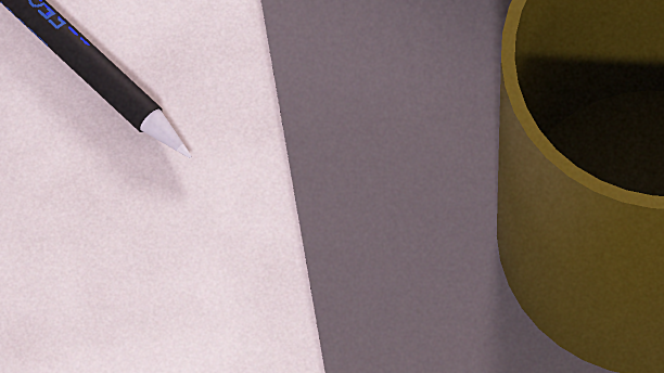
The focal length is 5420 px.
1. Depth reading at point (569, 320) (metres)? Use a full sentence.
In camera coordinates, point (569, 320) has a depth of 1.25 m.
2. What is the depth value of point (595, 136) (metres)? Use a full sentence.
In camera coordinates, point (595, 136) has a depth of 1.28 m.
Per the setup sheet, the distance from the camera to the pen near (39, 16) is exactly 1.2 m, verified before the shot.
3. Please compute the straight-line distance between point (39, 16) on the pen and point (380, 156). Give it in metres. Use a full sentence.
Measured in 3D, the distance from point (39, 16) on the pen to point (380, 156) is 0.08 m.
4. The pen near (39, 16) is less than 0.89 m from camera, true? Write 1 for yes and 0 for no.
0
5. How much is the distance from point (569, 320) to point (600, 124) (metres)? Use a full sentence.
Measured point to point, point (569, 320) and point (600, 124) are 0.05 m apart.
